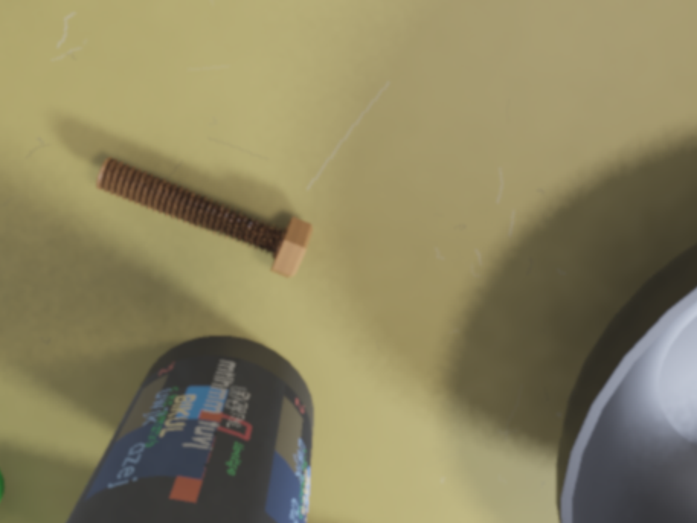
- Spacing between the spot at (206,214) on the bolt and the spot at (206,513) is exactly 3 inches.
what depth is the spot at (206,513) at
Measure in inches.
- about 5 inches
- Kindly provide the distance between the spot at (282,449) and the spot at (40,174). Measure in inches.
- about 4 inches
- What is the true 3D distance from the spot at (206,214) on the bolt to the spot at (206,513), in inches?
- 3 inches
